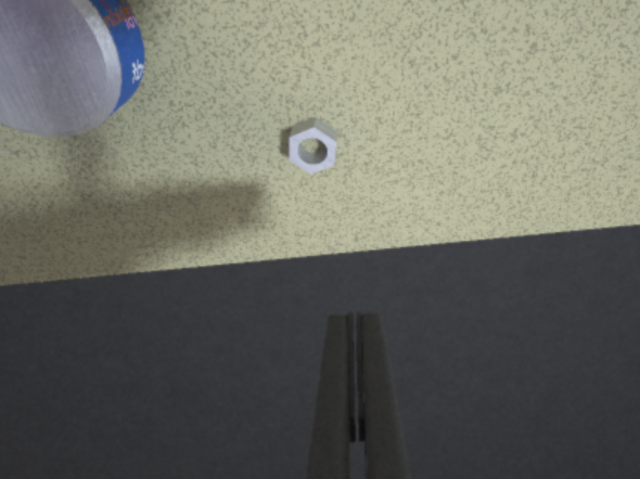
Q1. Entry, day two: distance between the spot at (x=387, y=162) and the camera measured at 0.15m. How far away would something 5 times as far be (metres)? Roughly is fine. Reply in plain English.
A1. It works out to 0.75m.

